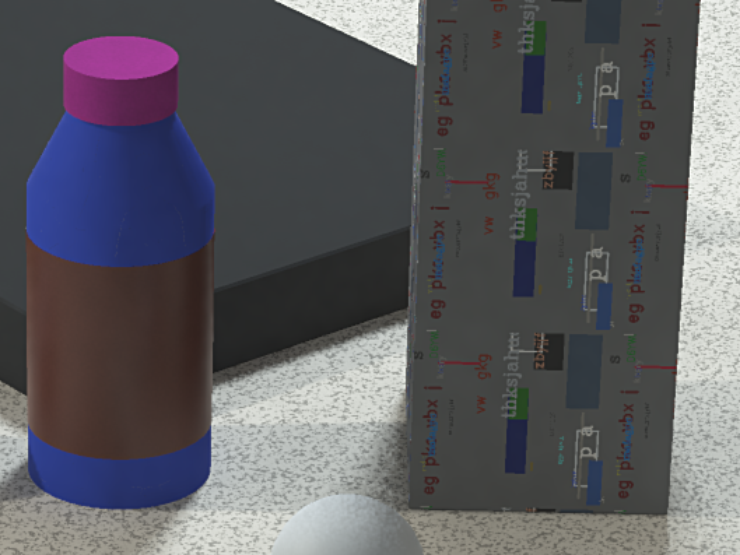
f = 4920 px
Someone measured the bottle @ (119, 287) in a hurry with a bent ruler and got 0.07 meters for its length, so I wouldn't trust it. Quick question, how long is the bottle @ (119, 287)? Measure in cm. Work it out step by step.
Distance from the camera ~ 130.0 cm
Endpoints: (120, 37), (120, 508)
Apparent size = 508 - 37 = 471 px
True size = distance from the camera * apparent size / focal length = 130.0 * 471 / 4920 = 12.4 cm
